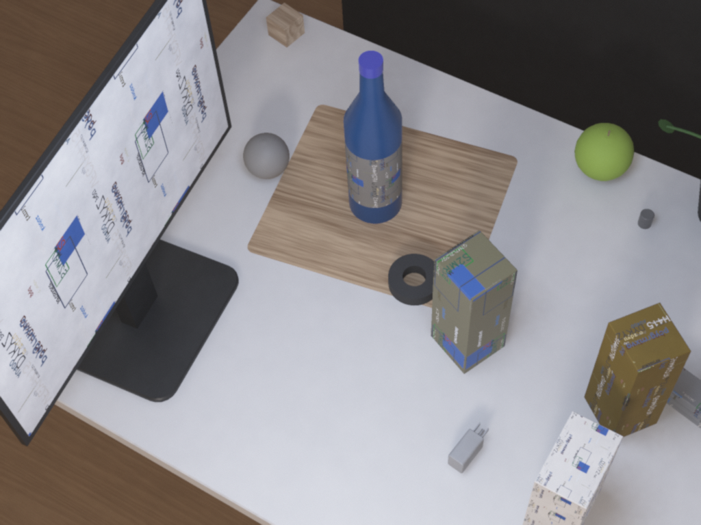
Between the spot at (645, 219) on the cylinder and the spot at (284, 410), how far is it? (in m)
0.56
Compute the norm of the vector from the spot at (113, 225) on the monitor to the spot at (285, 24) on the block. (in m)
0.56
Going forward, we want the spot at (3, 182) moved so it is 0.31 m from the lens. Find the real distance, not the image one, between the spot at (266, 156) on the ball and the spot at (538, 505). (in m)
0.63
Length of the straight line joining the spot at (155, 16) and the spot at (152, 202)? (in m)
0.25
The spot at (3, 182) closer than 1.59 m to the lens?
no
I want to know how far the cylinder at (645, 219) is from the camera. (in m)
1.56
